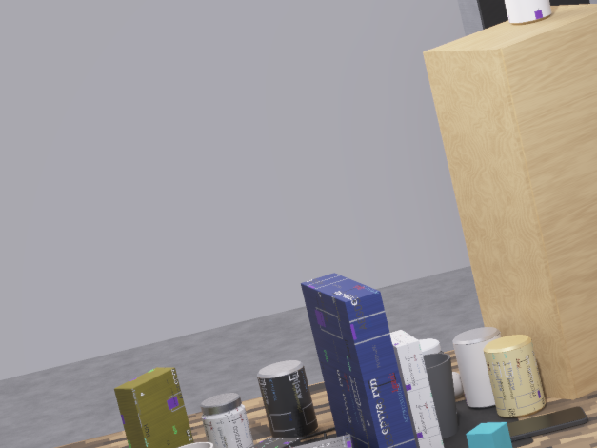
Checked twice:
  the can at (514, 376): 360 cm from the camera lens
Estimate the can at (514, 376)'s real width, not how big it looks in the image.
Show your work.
Depth ≈ 360.0 cm (as stated)
Endpoints: (490, 382), (538, 371)
Apparent size = √((538 - 490)² + (382 - 371)²) = 49 px
Focal length ≈ 3060 px
True size = depth × apparent size / focal length = 360.0 × 49 / 3060 = 5.8 cm
